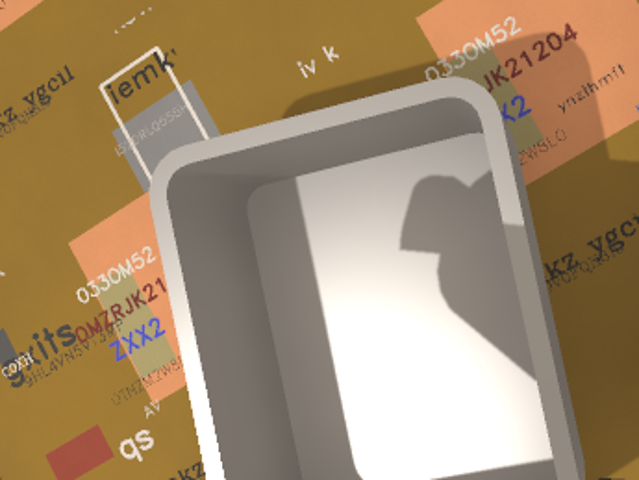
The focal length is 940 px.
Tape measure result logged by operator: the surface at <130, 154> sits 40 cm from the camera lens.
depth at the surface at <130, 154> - 40 cm.
